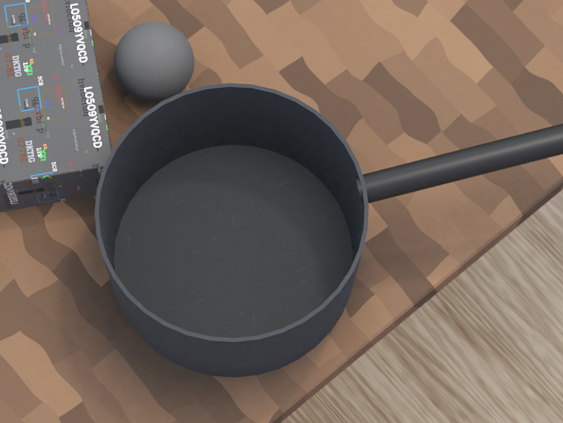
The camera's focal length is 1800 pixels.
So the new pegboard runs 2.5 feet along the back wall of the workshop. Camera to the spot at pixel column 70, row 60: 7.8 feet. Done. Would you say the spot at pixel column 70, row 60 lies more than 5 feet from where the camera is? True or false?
True.
